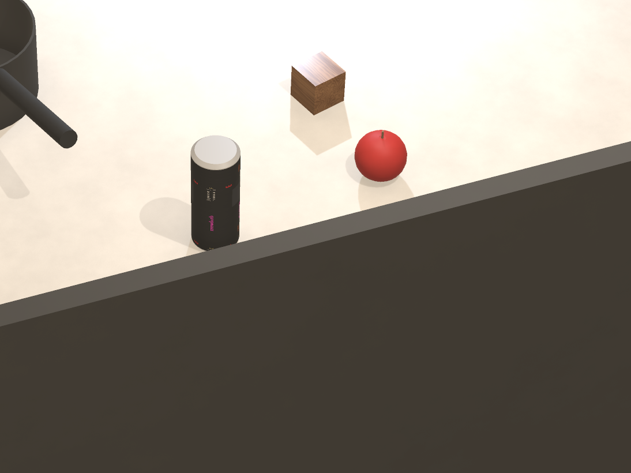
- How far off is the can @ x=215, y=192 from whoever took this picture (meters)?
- Roughly 2.06 meters
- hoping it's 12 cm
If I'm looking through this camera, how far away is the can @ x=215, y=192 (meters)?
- Roughly 2.06 meters
